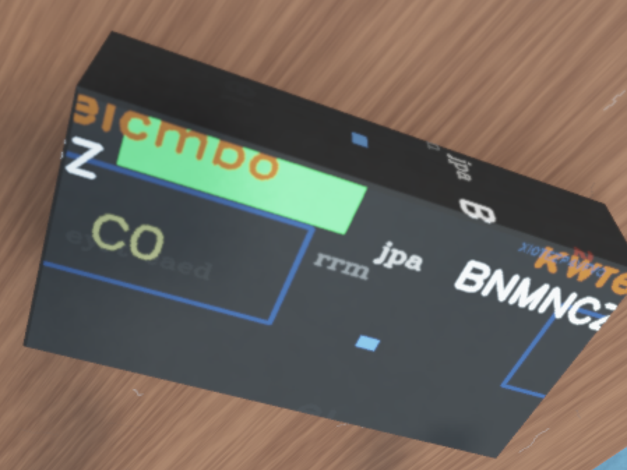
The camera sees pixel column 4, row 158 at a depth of 15cm.
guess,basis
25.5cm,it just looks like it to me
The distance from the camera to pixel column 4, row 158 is 15cm.
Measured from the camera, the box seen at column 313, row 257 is 13.2cm away.
